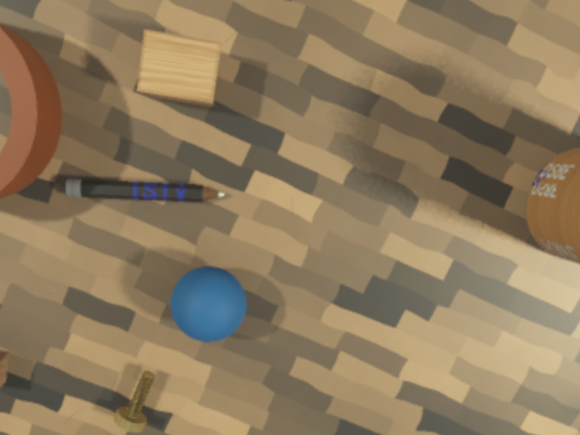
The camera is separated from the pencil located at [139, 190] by 32.6 cm.
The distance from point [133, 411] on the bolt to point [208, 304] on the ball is 9.2 cm.
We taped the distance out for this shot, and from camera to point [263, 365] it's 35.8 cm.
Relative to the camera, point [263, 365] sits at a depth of 35.8 cm.
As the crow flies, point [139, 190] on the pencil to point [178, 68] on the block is 7.1 cm.
